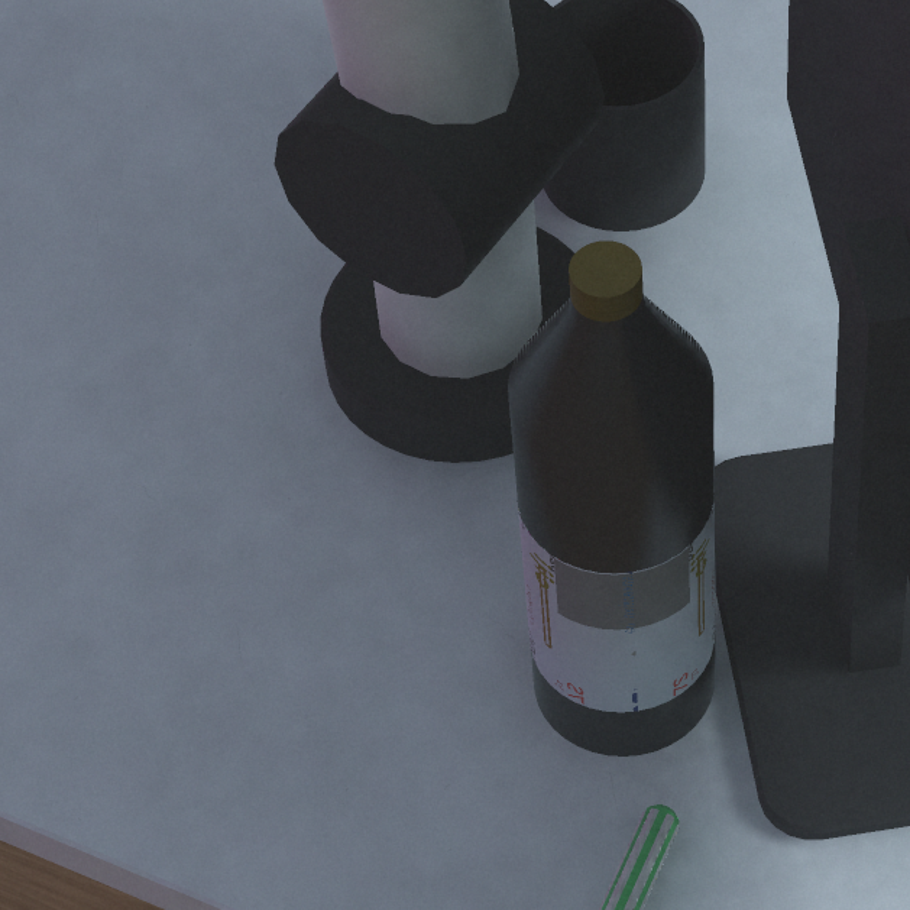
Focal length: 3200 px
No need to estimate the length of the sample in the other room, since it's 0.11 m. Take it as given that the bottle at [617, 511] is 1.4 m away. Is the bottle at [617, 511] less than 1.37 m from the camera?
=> no
